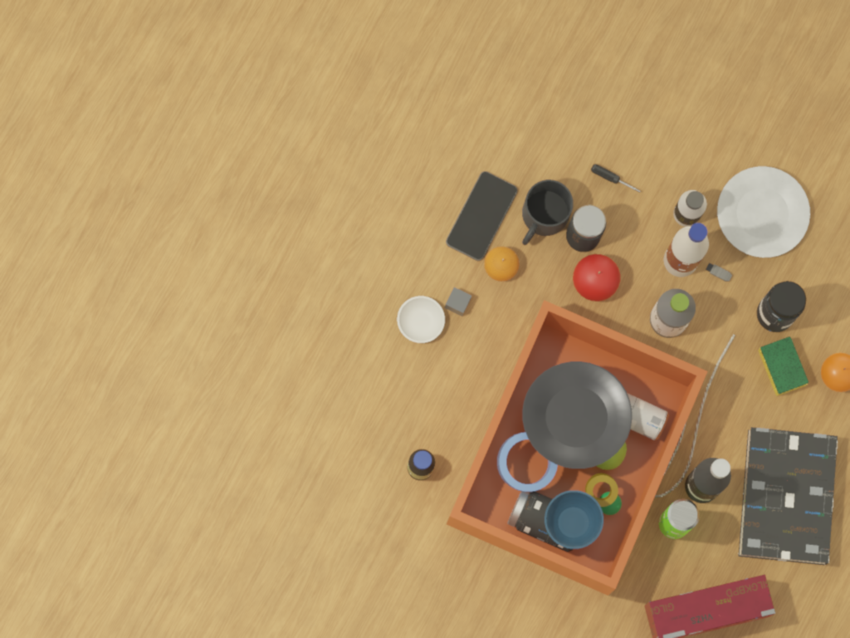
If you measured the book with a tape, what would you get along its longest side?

About 0.22 m.

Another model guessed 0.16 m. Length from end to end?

Roughly 0.22 m.

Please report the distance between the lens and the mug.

I'd say 5.09 m.

